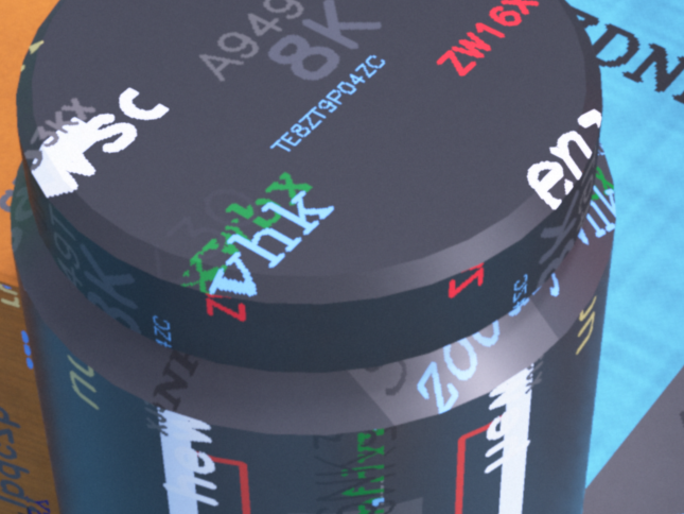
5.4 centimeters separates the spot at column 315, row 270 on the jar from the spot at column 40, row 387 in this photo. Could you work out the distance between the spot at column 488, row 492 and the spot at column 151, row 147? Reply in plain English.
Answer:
5.6 centimeters
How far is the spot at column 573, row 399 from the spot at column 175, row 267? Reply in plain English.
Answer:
I get 5.7 centimeters.
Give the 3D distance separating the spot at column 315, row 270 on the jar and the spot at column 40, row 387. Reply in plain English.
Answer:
According to the information above, 5.4 centimeters.
